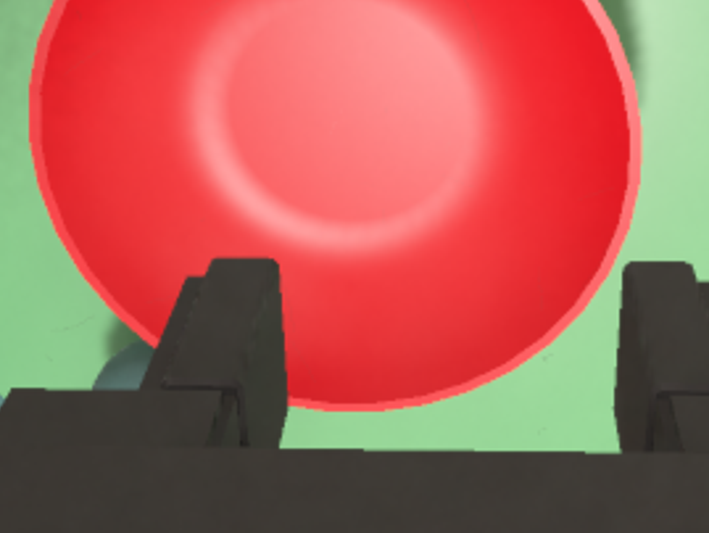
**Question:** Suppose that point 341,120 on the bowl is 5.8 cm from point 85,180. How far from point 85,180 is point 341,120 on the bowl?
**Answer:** 5.8 cm.

